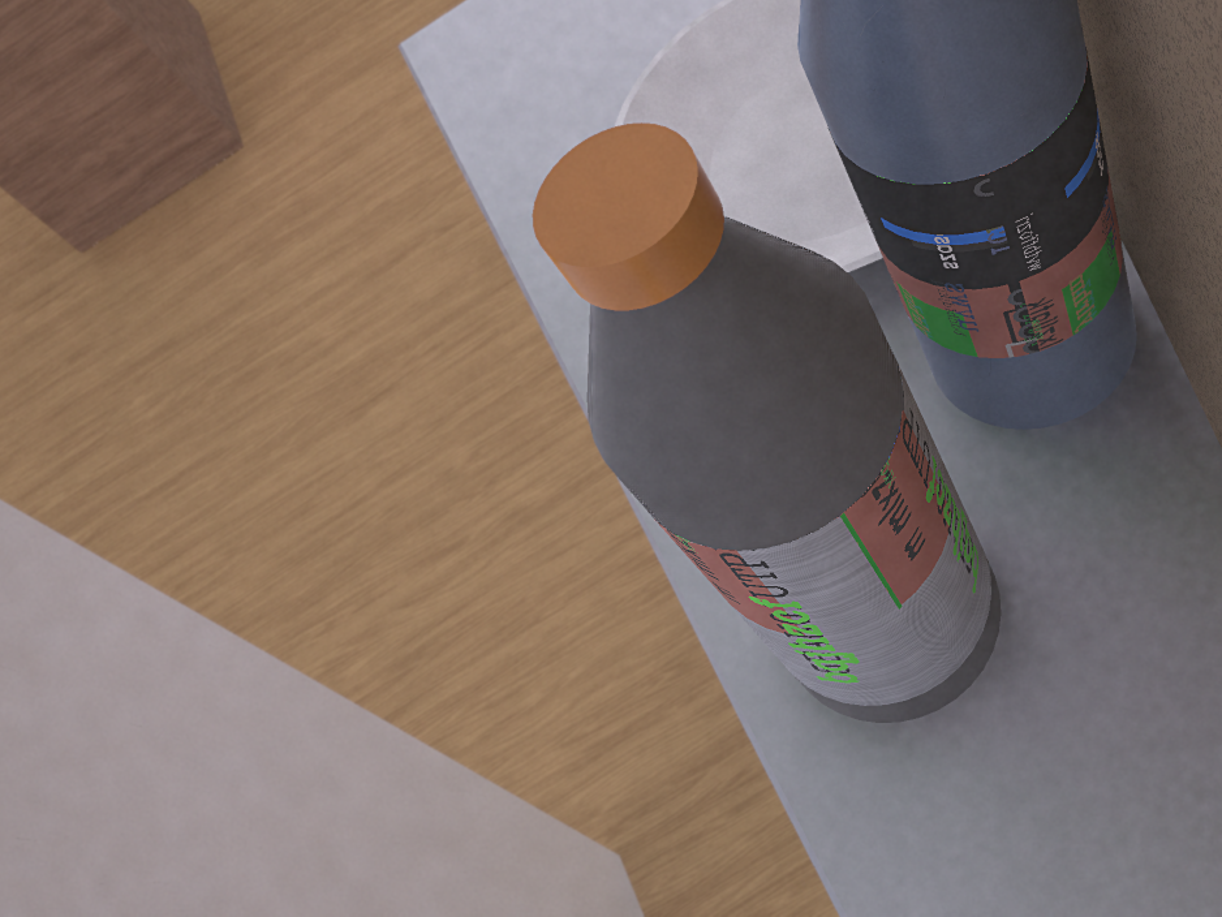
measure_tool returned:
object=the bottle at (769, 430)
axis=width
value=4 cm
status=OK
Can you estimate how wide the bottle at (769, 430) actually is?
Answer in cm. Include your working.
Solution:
Actual size ≈ 4.0 cm (as stated)
So the width is 4.0 cm.
